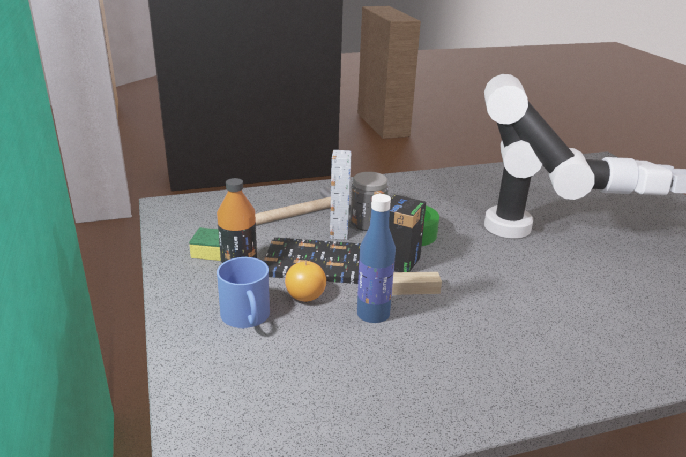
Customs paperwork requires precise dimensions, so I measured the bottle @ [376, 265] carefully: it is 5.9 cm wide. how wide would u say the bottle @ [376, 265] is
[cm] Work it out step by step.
Actual size ≈ 5.9 cm (your figure)
There's nothing to calculate: the width is 5.9 cm.
